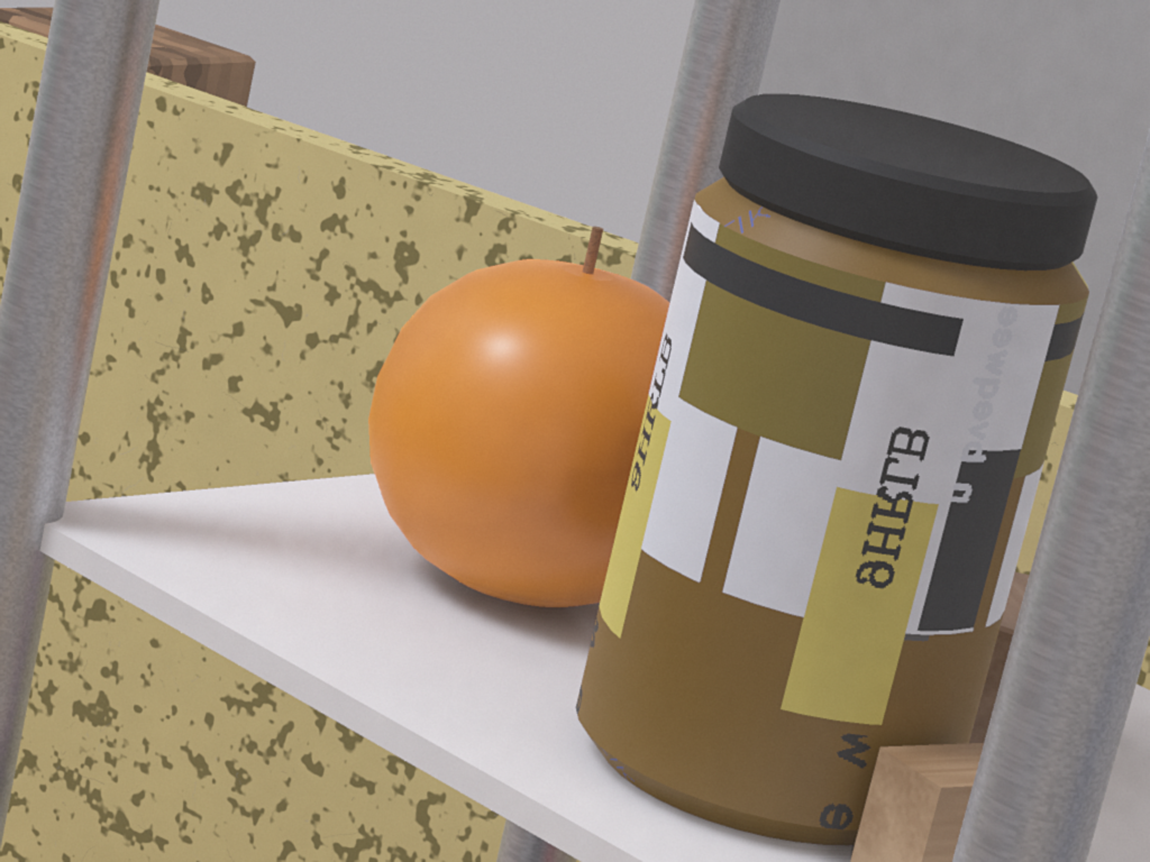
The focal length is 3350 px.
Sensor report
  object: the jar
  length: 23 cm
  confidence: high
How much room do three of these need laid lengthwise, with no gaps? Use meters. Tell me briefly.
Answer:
It works out to 0.69 m.
